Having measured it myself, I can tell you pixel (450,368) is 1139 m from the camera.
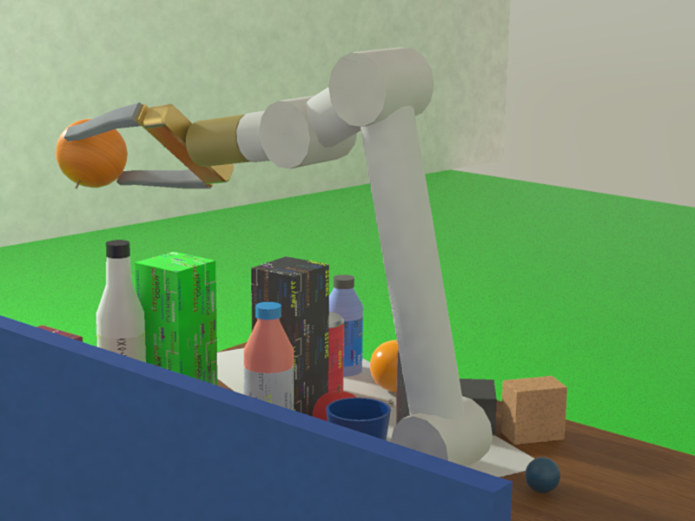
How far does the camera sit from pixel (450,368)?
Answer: I think there's been a mix-up: it looks like 1139 mm, not 1139 m.
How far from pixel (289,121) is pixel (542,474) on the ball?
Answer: 517 mm.
